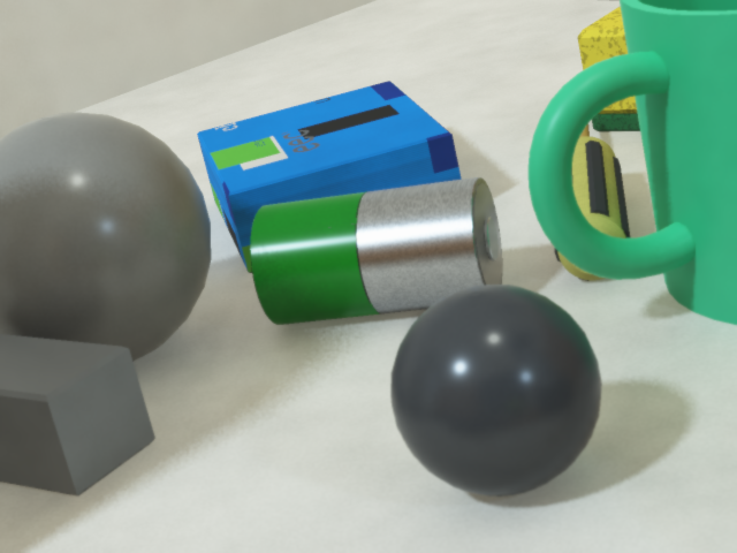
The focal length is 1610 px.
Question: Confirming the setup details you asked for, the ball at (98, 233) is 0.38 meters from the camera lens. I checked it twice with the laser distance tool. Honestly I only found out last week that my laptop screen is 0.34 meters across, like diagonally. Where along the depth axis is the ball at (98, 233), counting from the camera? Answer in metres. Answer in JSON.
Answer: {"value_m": 0.38}

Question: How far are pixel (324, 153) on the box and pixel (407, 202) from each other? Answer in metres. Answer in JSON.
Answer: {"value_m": 0.08}

